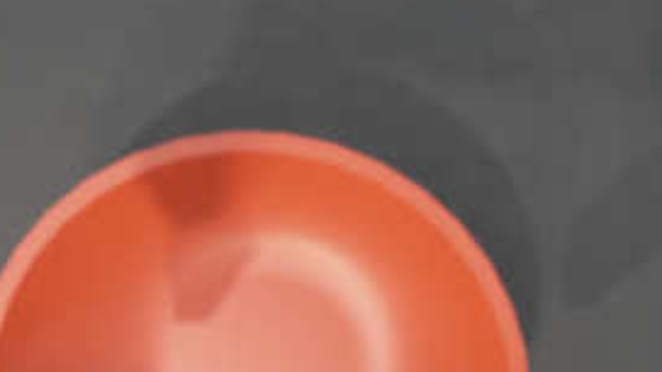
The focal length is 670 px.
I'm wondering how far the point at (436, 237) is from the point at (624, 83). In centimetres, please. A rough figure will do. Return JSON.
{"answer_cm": 6}
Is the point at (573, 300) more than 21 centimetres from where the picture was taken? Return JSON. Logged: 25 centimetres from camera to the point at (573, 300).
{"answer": true}
